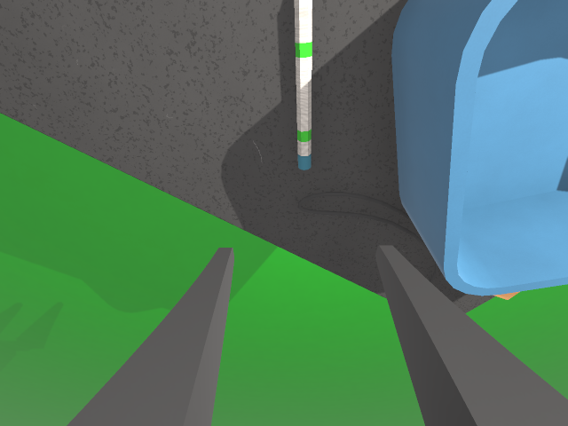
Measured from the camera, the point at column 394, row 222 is 26 centimeters away.
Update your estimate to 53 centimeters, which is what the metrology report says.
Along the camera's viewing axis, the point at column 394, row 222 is 53 centimeters out.
